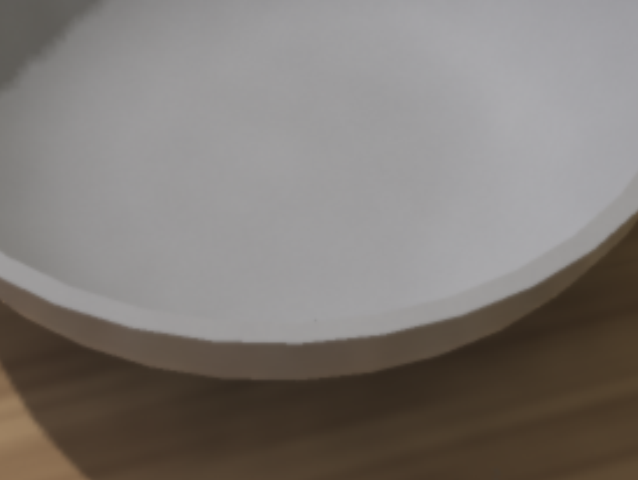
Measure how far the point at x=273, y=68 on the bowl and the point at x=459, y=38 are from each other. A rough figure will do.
Between the point at x=273, y=68 on the bowl and the point at x=459, y=38, the distance is 1 inch.
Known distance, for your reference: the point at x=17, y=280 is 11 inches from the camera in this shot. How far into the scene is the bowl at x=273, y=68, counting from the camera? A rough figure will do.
In camera coordinates, the bowl at x=273, y=68 has a depth of 13 inches.
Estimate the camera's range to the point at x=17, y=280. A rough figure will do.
The camera sees the point at x=17, y=280 at a depth of 11 inches.
